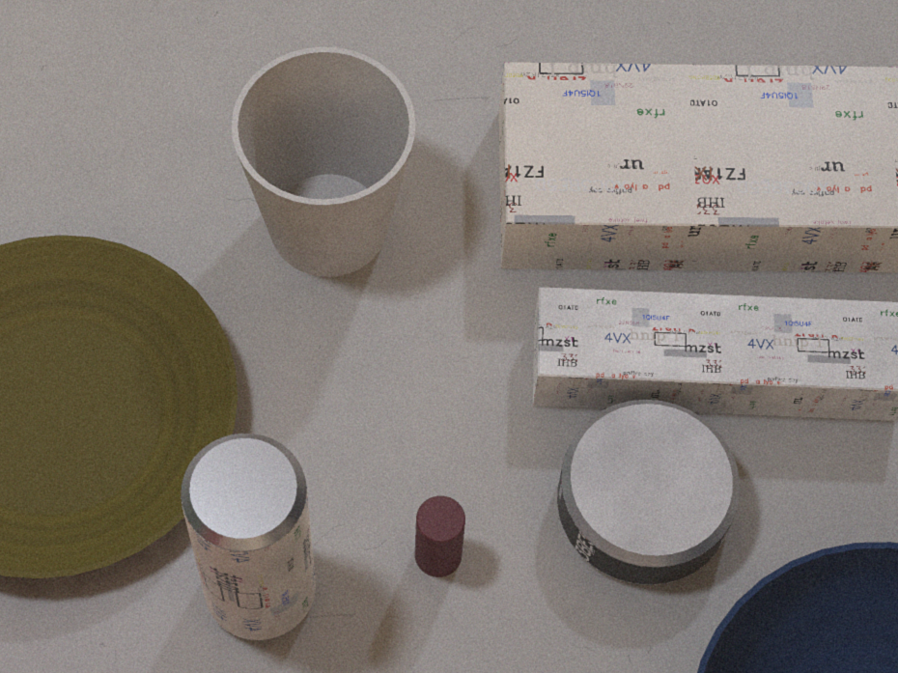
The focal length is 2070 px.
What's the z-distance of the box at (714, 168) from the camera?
1.04 m from the camera.

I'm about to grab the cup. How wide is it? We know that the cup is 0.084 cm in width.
I think there's been a mix-up: it looks like 0.084 m, not 0.084 cm.

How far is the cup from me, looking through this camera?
The cup sits about 1.073 m away.

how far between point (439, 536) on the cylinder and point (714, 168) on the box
About 0.24 m.

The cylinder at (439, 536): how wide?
Around 0.022 m, I'd say.

